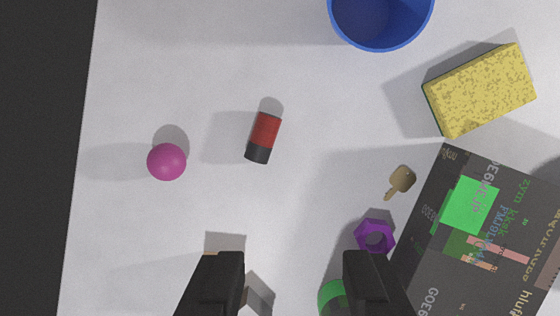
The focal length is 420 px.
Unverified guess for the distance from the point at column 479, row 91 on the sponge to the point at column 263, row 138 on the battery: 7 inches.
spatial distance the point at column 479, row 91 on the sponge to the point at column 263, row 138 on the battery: 9 inches
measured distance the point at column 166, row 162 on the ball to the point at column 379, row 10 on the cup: 10 inches
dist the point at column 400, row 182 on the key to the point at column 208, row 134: 8 inches
